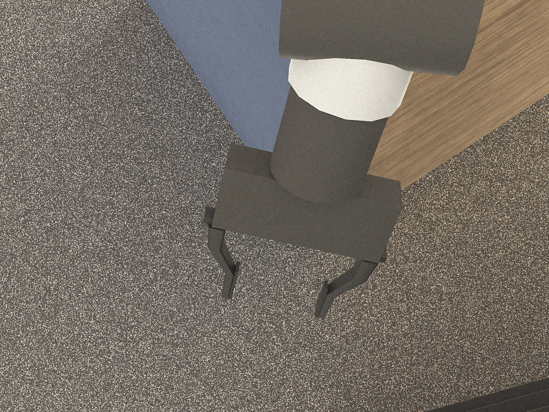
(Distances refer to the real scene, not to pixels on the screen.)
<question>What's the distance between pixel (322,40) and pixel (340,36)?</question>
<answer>10 millimetres</answer>
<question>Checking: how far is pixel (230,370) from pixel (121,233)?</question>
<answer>411 millimetres</answer>
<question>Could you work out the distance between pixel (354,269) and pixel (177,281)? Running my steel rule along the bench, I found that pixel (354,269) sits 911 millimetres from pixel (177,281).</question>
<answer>911 millimetres</answer>
